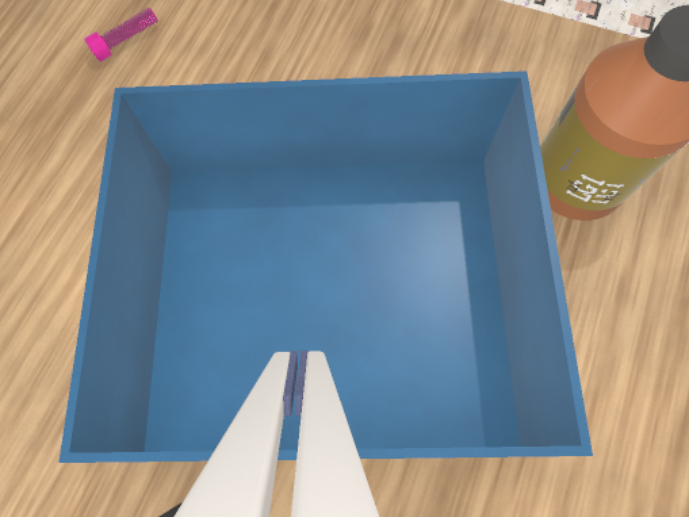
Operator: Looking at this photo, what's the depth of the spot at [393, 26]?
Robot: About 39.3 cm from the camera.
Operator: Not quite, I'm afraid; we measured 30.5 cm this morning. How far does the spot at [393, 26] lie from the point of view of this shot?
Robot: It's 30.5 cm away.
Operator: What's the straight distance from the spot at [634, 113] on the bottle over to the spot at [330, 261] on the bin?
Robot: I get 13.7 cm.
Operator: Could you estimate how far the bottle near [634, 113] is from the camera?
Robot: 19.4 cm.
